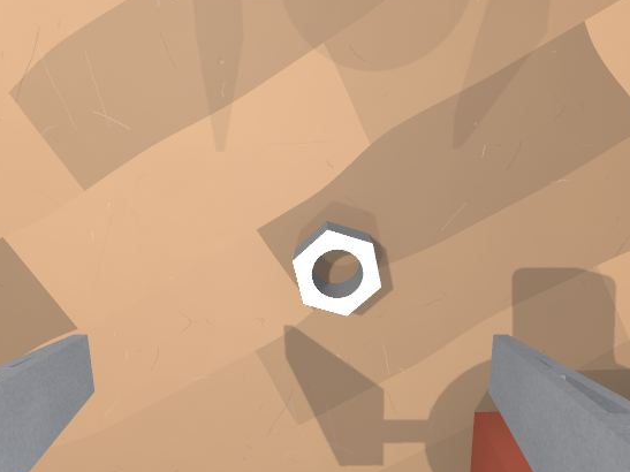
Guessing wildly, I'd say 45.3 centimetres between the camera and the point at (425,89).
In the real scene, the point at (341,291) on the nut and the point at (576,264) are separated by 12.6 centimetres, point to point.
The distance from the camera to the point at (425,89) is 19.9 centimetres.
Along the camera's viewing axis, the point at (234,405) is 24.2 centimetres out.
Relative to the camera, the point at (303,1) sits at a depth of 19.1 centimetres.
